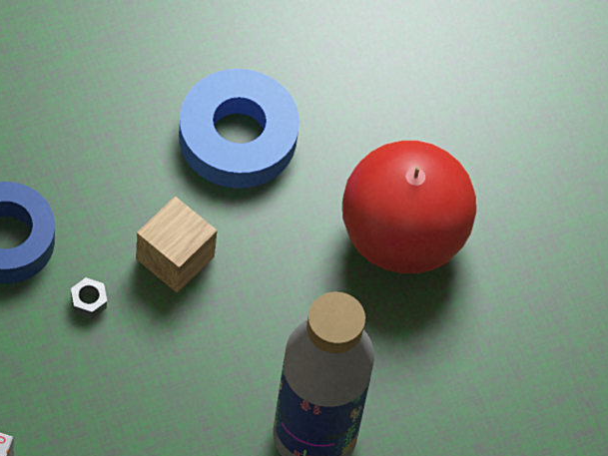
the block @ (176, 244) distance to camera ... 1.73 metres.
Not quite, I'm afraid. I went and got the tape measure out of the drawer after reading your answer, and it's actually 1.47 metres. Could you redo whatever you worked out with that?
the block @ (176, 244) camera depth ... 1.47 metres.
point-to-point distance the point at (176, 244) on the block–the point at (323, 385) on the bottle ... 0.14 metres.
